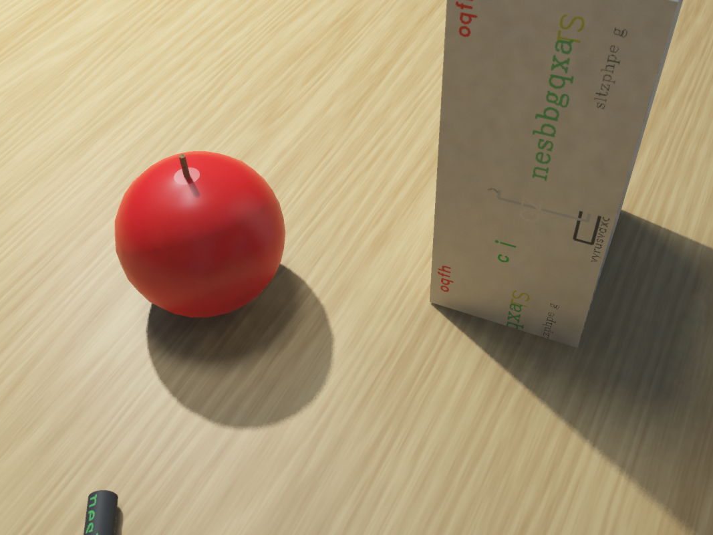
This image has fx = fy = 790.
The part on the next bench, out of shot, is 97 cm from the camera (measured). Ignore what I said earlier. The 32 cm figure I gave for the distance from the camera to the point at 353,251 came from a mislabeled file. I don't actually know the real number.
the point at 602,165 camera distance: 26.4 cm
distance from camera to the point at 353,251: 37.6 cm
